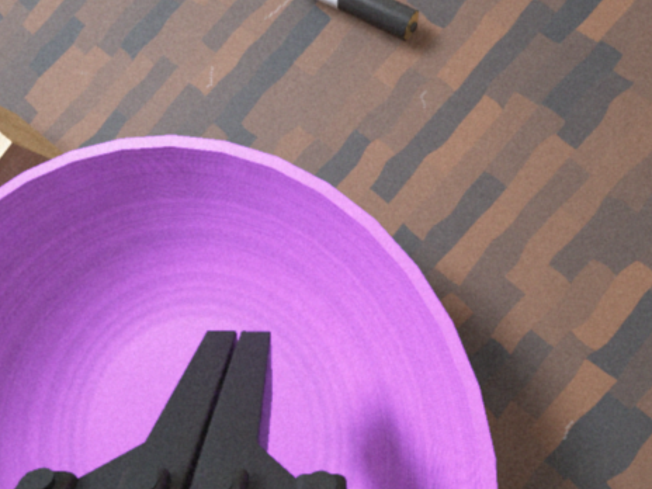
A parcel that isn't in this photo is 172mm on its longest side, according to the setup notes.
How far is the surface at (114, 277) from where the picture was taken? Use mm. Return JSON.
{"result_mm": 159}
